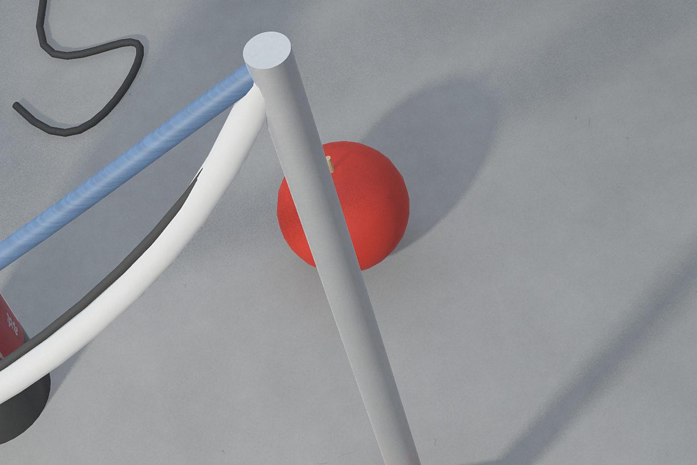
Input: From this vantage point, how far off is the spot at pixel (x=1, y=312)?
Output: I'd estimate 761 millimetres.
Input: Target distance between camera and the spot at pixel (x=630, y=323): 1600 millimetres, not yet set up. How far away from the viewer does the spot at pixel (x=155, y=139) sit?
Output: 481 millimetres, roughly.
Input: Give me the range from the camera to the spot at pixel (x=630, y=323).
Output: Depth: 779 millimetres.
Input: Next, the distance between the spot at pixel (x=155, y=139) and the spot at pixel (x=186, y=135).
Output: My estimate is 10 millimetres.
